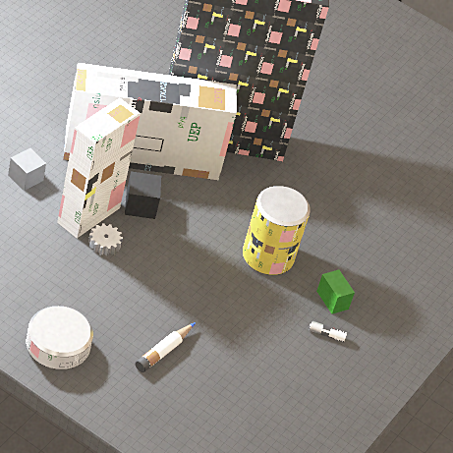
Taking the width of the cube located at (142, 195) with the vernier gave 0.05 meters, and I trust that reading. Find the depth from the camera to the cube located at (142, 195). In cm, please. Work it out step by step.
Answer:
Real span ≈ 5.0 cm (given)
Opposite edges: (126, 192), (159, 197)
Span in pixels = √((159 - 126)² + (197 - 192)²) = 33 px
Focal length ≈ 1960 px
Distance from the camera = focal length × real span / span in pixels = 1960 × 5.0 / 33 = 297.0 cm
